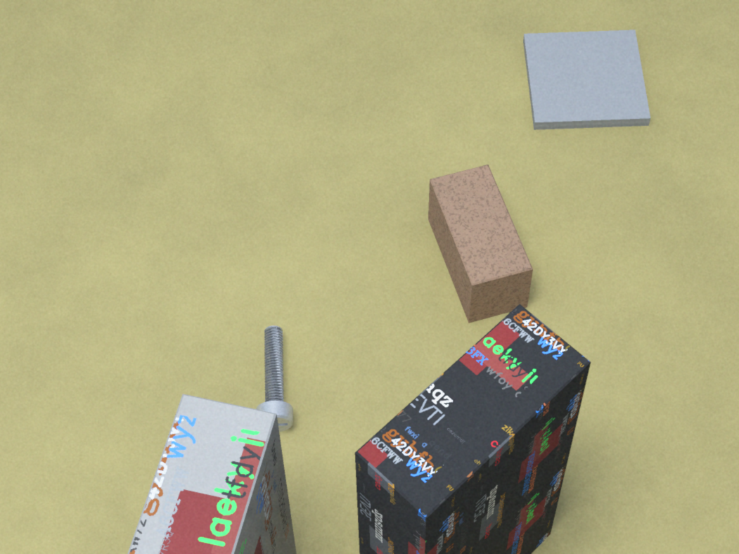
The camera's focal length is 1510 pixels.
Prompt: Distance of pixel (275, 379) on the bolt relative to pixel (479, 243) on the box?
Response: approximately 12.8 centimetres

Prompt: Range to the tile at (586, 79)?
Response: approximately 89.2 centimetres

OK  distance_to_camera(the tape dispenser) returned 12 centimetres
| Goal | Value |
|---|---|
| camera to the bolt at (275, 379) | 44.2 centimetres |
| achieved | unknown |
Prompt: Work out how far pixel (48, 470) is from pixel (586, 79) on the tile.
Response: approximately 38.3 centimetres

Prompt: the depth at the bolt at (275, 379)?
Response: approximately 78 centimetres

